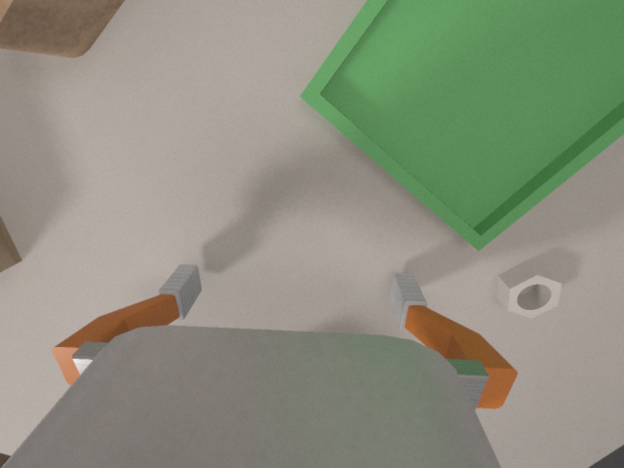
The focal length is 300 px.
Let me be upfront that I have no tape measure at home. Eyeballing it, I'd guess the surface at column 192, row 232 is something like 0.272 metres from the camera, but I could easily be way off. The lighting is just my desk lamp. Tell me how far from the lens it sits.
Approx. 0.133 metres
